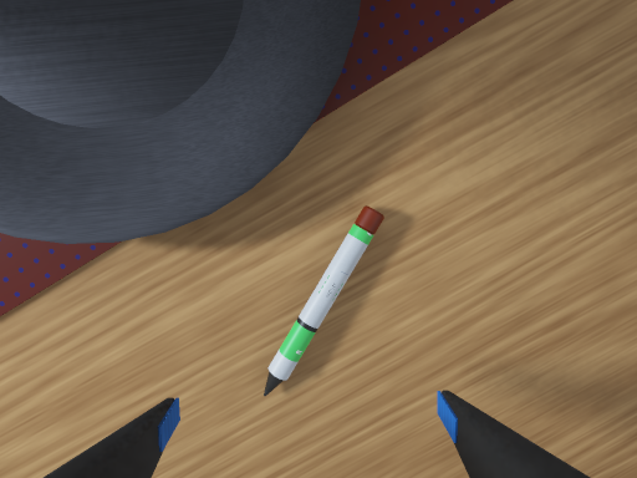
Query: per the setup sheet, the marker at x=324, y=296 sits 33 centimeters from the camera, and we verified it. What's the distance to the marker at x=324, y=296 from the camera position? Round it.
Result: The camera sees the marker at x=324, y=296 at a depth of 33 centimeters.
